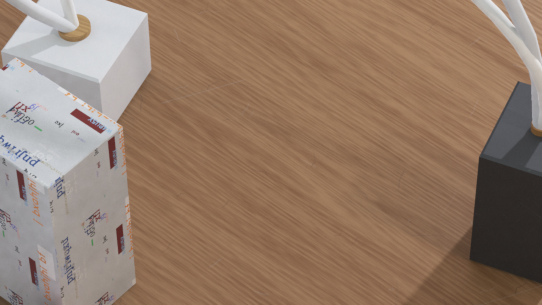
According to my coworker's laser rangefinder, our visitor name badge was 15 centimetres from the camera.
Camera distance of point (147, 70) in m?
1.67 meters

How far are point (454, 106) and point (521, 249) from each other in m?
0.17 meters

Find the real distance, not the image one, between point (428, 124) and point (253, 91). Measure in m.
0.14 meters

